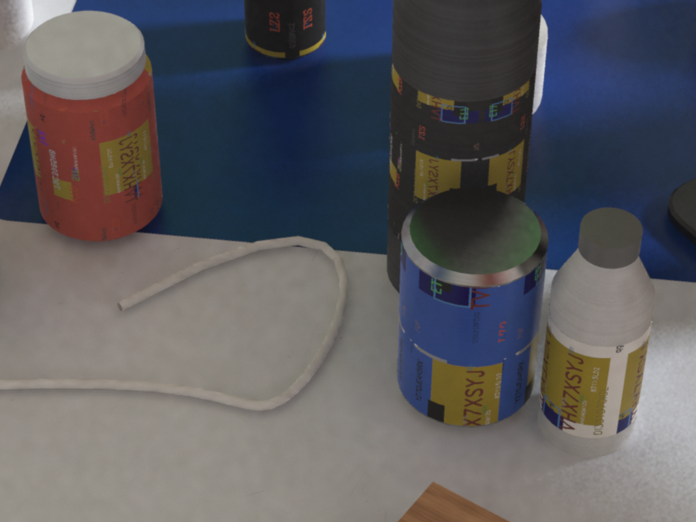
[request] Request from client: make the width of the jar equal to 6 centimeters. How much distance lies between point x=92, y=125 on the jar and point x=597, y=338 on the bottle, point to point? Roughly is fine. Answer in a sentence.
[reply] Point x=92, y=125 on the jar and point x=597, y=338 on the bottle are 31 centimeters apart.
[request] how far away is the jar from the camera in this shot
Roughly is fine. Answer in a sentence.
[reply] The range from the camera to the jar is 103 centimeters.
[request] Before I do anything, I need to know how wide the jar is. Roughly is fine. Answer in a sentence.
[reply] Edge to edge, the jar spans 7 centimeters.
